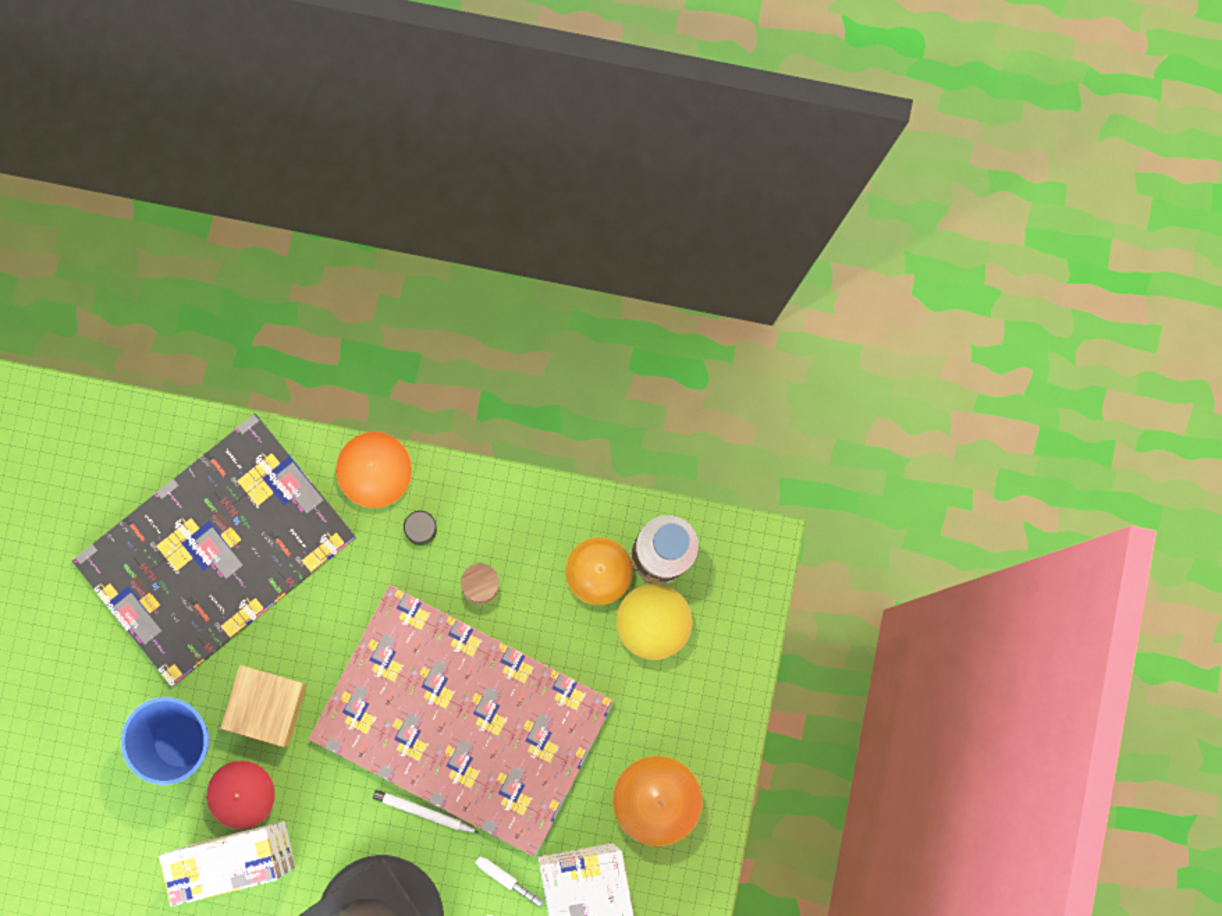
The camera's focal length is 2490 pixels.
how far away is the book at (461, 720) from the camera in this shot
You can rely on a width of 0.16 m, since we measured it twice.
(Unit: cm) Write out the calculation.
True size ≈ 16.0 cm, as given
Edges: (421, 798), (501, 643)
Size in the image = √((501 − 421)² + (798 − 643)²) = 174 px
Distance = focal length × true size / size in the image = 2490 × 16.0 / 174 = 229.0 cm
